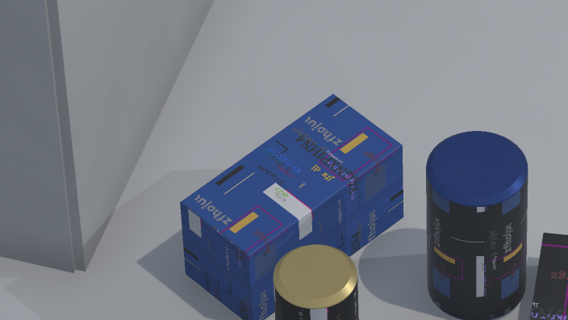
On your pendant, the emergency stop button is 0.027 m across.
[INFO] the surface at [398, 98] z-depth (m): 2.79
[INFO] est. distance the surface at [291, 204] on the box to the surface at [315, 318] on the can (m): 0.15
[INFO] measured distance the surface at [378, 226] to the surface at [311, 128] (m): 0.08
